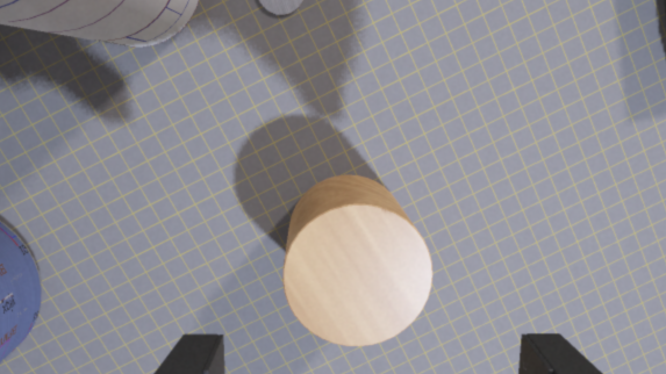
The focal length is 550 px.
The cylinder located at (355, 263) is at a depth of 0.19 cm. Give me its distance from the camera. About 0.187 metres, going by the photo. Is 0.19 cm a typo?
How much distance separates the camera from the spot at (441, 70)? 0.232 metres.
